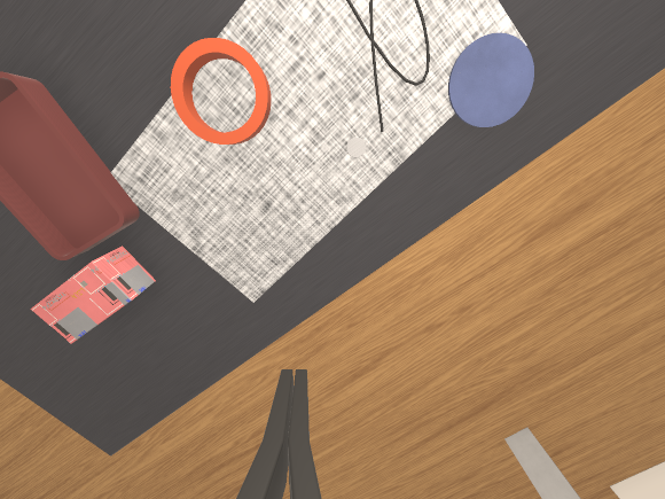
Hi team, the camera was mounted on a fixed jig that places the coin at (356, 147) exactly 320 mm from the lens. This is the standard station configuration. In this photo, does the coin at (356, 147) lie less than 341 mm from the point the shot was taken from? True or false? True.
